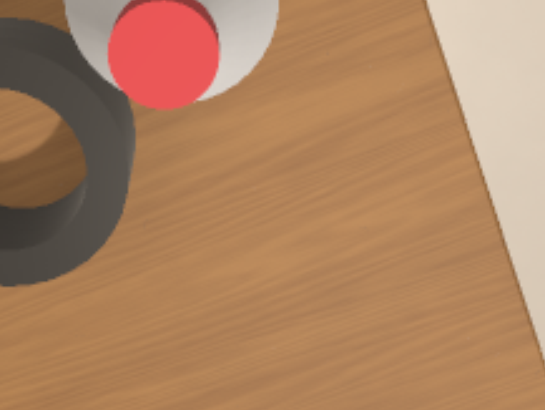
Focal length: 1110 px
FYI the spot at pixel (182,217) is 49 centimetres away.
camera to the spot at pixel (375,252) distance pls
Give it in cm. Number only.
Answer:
50
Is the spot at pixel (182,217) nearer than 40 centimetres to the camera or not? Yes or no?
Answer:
no
